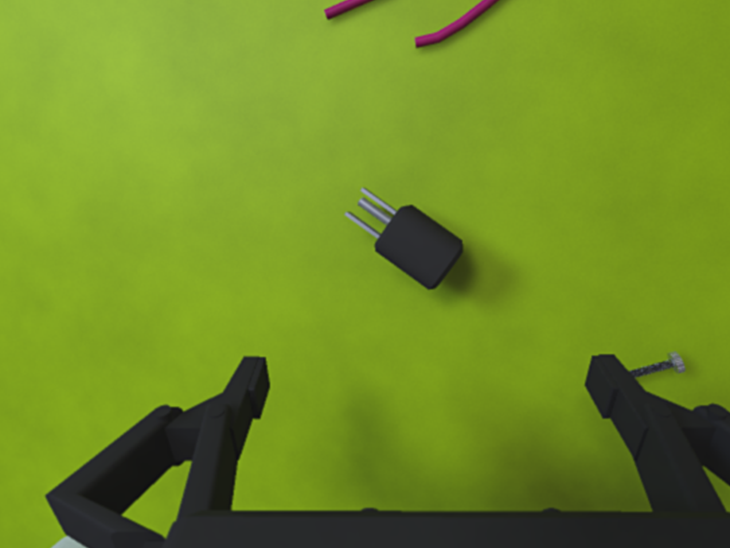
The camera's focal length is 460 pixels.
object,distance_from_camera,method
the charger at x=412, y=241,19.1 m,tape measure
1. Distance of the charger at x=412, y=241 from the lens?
About 19.1 centimetres, going by the photo. Is 19.1 m a typo?
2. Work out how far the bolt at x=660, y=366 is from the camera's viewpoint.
around 20.4 centimetres
